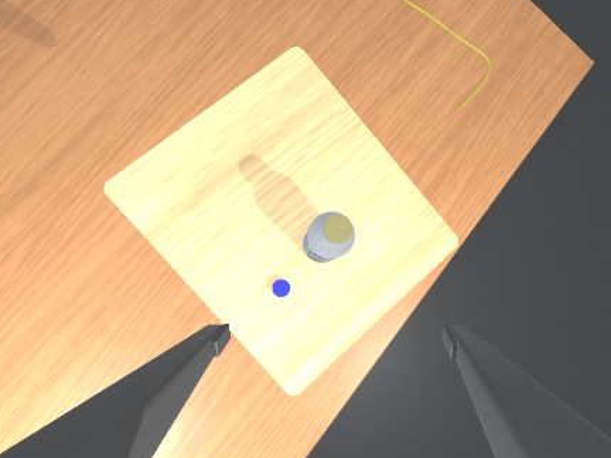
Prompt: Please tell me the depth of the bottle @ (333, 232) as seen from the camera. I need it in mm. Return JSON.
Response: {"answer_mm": 395}

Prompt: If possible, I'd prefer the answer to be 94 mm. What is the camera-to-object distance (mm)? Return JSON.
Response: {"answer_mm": 395}

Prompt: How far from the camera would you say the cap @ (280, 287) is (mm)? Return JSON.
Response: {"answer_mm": 539}

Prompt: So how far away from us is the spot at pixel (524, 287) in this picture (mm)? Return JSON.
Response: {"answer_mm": 1234}

